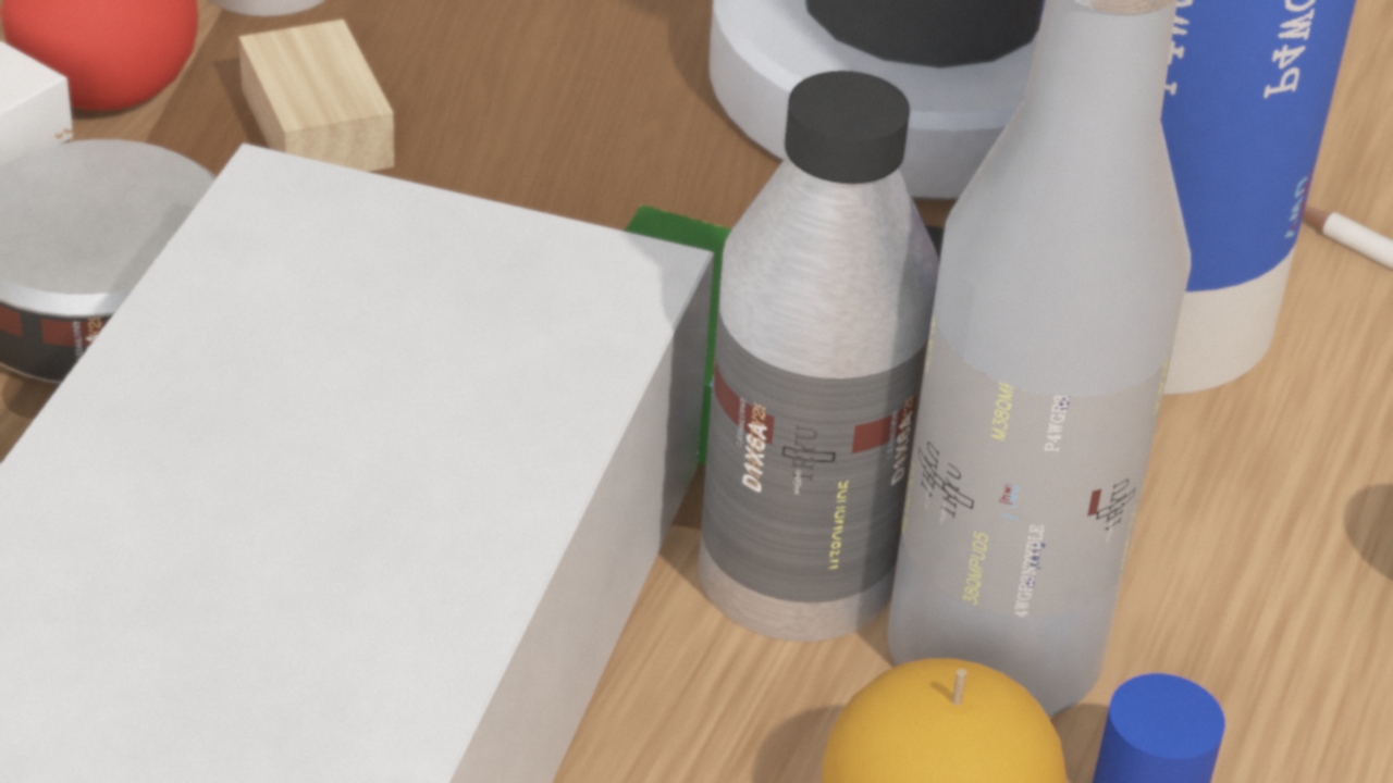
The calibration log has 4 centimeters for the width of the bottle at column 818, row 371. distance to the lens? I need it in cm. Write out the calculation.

Actual size ≈ 4.0 cm (given)
Opposite edges: (716, 340), (923, 370)
Apparent size = √((923 - 716)² + (370 - 340)²) = 209 px
Focal length ≈ 2790 px
Distance from the camera = focal length × actual size / apparent size = 2790 × 4.0 / 209 = 53.4 cm
